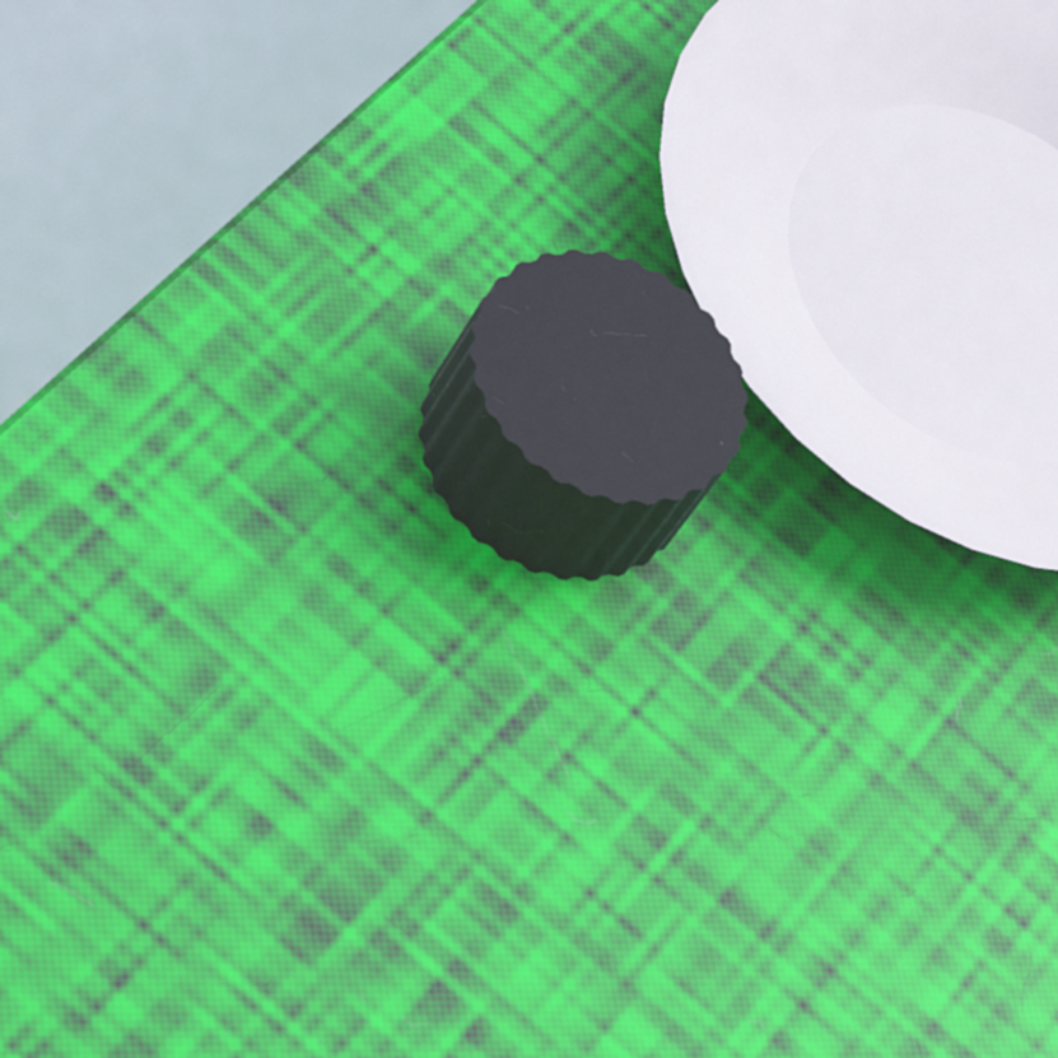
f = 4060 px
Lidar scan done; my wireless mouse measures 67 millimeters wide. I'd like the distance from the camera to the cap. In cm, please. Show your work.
True size ≈ 5.6 cm
Edges: (462, 331), (700, 499)
Size in pixels = √((700 - 462)² + (499 - 331)²) = 291 px
Distance from the camera = focal length · true size / size in pixels = 4060 · 5.6 / 291 = 78.1 cm
